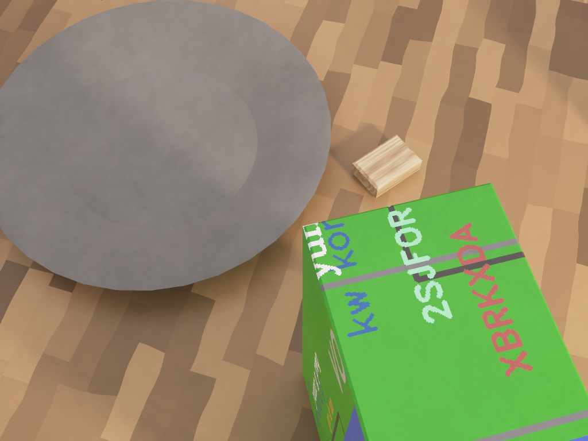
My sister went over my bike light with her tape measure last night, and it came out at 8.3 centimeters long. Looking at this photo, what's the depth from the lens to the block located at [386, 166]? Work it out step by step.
Physical span ≈ 3.5 cm
Edge pixels: (361, 182), (411, 149)
Span in pixels = √((411 - 361)² + (182 - 149)²) = 60 px
Focal length ≈ 670 px
Distance = focal length · physical span / span in pixels = 670 · 3.5 / 60 = 39.1 cm
